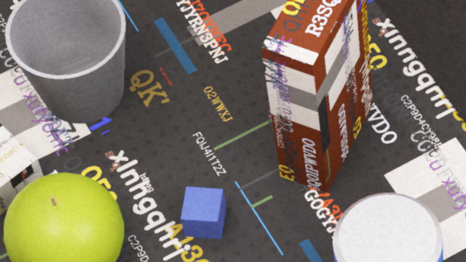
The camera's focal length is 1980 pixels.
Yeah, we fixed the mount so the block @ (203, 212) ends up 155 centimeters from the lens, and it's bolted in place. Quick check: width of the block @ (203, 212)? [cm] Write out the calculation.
Depth = 155.0 cm, as given
Edges: (182, 211), (224, 214)
Size in the image = sqrt((224 - 182)^2 + (214 - 211)^2) = 42 px
Real size = depth * size in the image / focal length = 155.0 * 42 / 1980 = 3.3 cm
